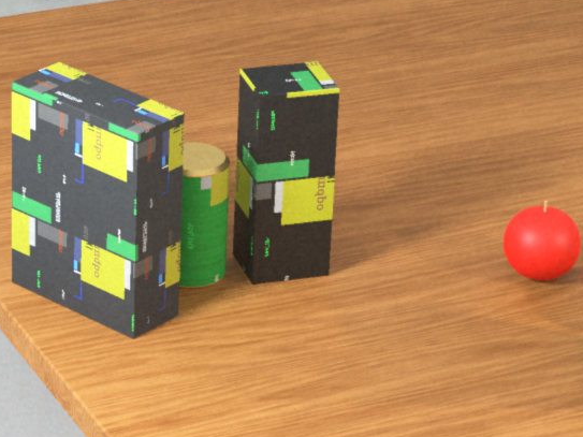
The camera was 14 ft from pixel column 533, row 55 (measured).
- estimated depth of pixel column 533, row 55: 14 ft
